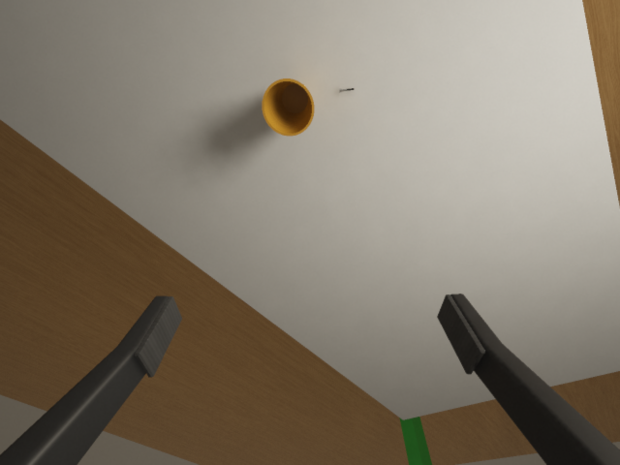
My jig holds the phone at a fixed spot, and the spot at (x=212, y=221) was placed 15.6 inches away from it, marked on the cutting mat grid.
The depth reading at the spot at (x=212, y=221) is 15.6 inches.
